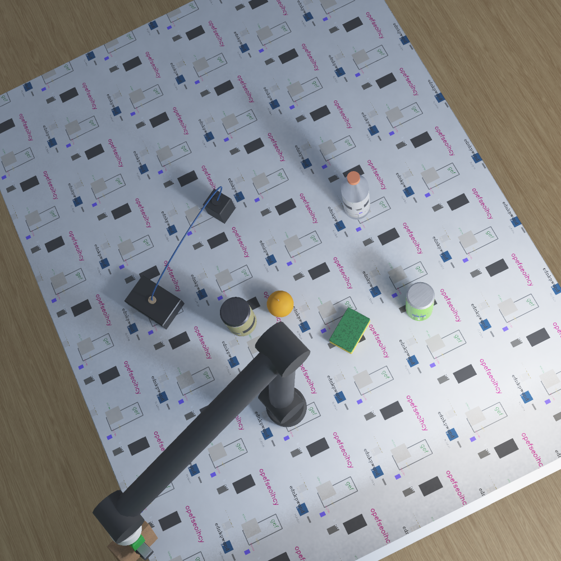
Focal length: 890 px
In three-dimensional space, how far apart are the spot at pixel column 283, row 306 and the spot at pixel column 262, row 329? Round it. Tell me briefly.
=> Looks like 0.1 metres.
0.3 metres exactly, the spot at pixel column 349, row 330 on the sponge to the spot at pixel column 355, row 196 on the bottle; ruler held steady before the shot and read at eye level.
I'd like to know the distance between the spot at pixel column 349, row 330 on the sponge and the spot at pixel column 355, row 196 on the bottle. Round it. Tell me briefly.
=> I'll go with the given 0.3 metres.
